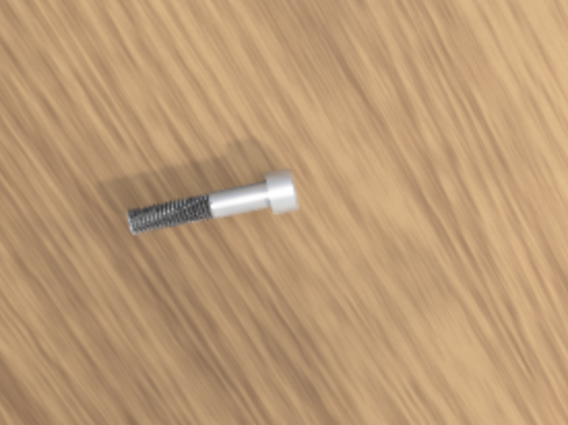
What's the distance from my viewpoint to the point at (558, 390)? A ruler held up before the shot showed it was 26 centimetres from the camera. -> 26 centimetres
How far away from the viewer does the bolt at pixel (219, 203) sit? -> 23.2 centimetres
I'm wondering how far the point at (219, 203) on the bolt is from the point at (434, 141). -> 6.4 centimetres
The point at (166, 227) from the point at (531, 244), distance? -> 10.8 centimetres
